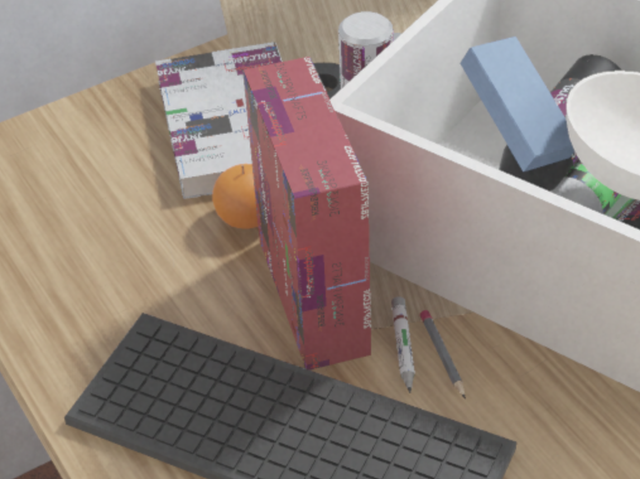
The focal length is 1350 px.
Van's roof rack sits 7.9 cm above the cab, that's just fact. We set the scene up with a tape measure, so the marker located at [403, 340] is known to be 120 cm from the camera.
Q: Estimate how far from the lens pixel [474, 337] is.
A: ~121.7 cm
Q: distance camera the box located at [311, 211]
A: ~106.1 cm
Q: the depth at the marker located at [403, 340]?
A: 120 cm
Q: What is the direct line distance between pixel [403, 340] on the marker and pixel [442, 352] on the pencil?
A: ~3.6 cm
